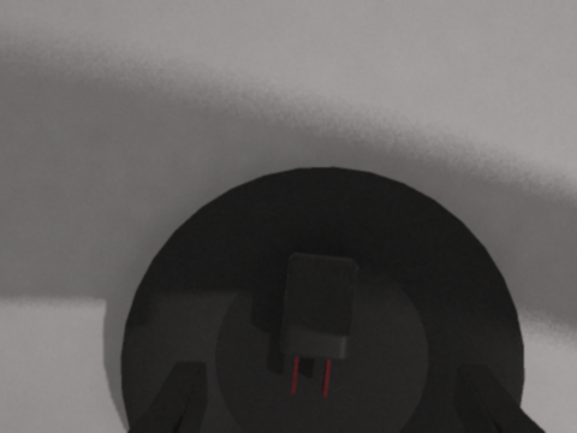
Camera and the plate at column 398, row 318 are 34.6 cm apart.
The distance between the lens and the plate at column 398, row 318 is 34.6 cm.
